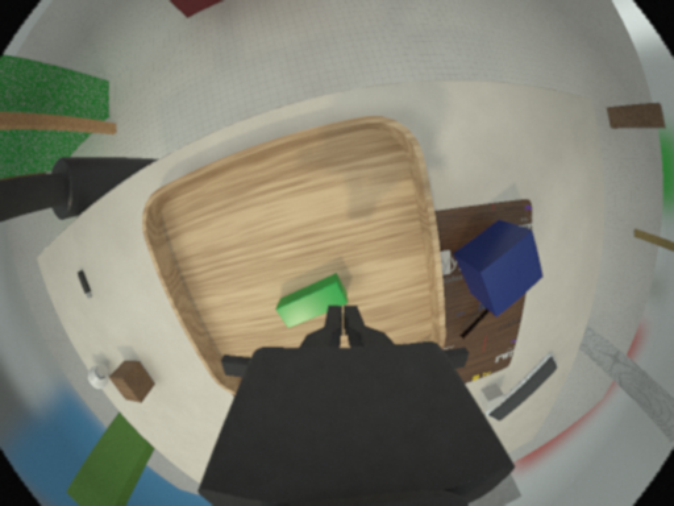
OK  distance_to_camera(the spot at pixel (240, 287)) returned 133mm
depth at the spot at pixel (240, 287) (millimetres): 133
